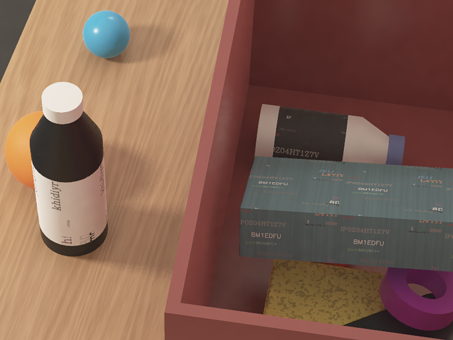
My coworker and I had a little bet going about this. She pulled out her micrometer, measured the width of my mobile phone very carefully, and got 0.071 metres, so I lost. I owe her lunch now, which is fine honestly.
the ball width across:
0.042 metres
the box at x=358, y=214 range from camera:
0.989 metres
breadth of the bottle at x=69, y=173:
0.055 metres
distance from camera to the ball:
1.233 metres
